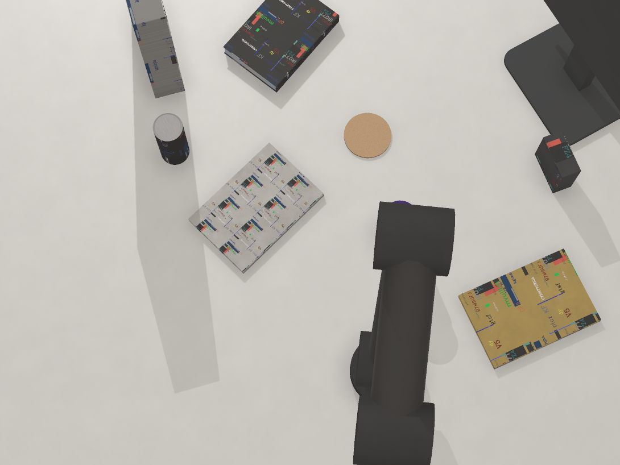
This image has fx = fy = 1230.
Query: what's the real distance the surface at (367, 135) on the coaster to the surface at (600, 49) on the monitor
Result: 0.45 m
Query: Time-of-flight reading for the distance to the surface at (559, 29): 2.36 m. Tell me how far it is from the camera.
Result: 2.36 m
